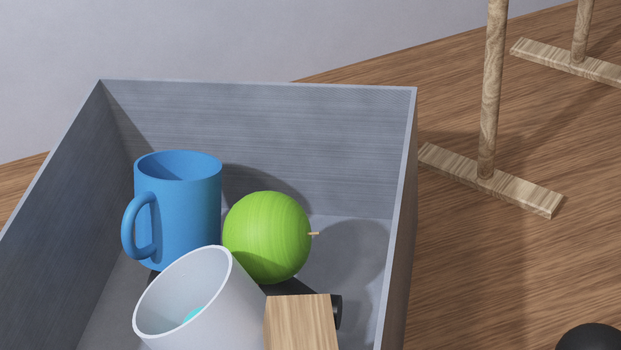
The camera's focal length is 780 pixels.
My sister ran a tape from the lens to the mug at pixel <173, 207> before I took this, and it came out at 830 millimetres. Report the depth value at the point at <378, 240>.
Approx. 978 millimetres
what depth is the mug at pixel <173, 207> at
830 millimetres
